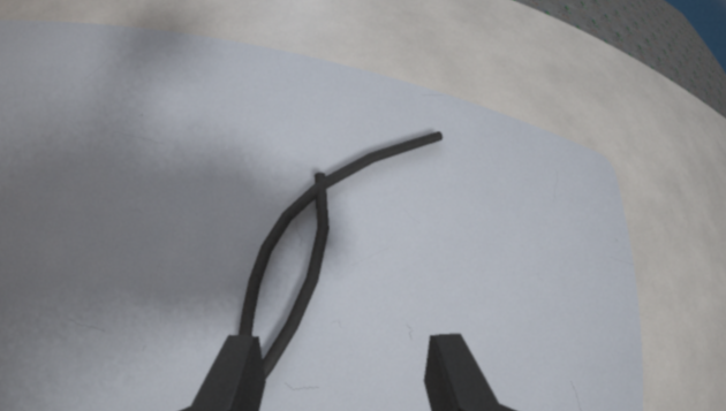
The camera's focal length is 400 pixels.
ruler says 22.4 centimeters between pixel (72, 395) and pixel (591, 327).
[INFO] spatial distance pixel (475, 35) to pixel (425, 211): 16.1 centimeters.
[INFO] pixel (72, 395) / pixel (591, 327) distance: 22.4 centimeters.
